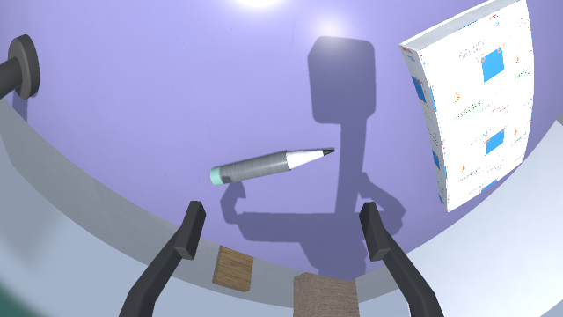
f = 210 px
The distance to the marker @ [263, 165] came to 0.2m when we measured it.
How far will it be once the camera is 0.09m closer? 0.11m.
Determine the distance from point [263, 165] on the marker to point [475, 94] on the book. 0.216m.
